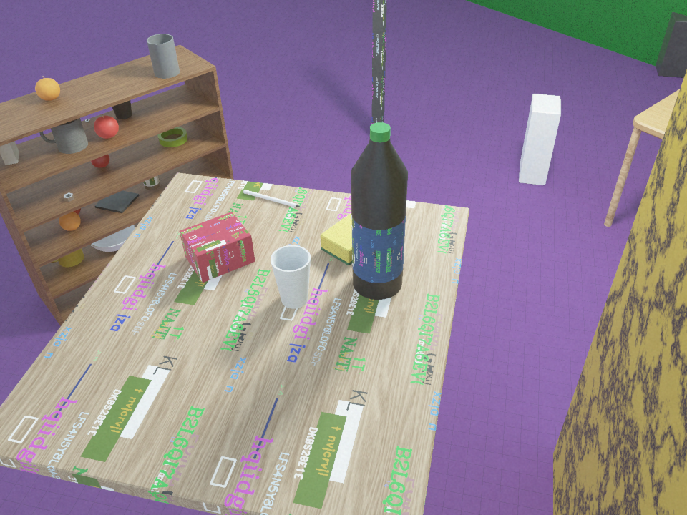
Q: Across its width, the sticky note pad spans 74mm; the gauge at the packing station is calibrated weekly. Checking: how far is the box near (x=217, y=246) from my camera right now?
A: About 1136mm from the camera.
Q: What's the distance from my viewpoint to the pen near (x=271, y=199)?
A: The pen near (x=271, y=199) sits about 1335mm away.
